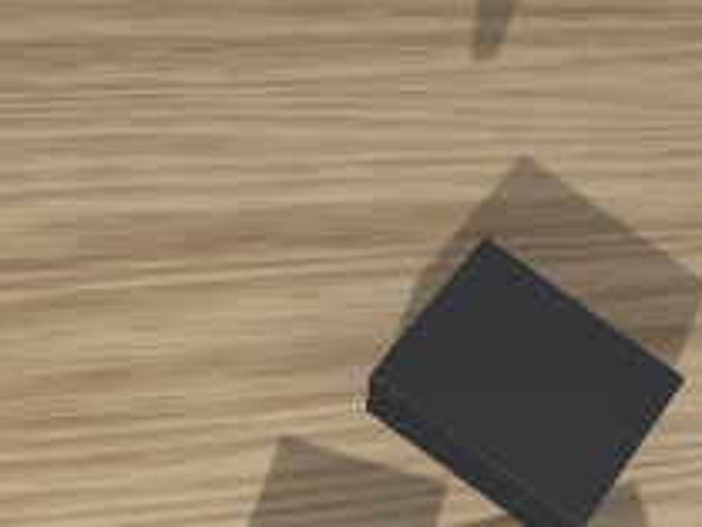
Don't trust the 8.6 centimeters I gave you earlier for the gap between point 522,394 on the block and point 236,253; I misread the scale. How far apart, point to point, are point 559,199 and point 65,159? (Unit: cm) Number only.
11.2
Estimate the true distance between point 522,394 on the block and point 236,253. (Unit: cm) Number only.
7.6
